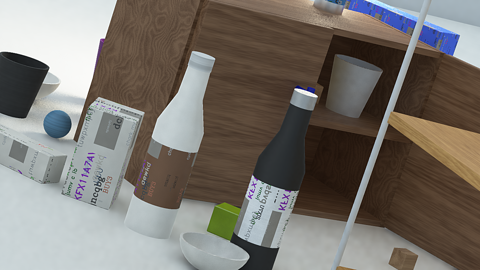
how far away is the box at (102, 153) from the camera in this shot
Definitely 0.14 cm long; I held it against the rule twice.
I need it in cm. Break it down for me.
0.14 cm can't be right, so I'll go by the picture.
Actual size ≈ 13.6 cm
Edge pixels: (86, 202), (118, 103)
Size in the image = sqrt((118 - 86)^2 + (202 - 103)^2) = 104 px
Focal length ≈ 1860 px
Depth = focal length * actual size / size in the image = 1860 * 13.6 / 104 = 243.2 cm
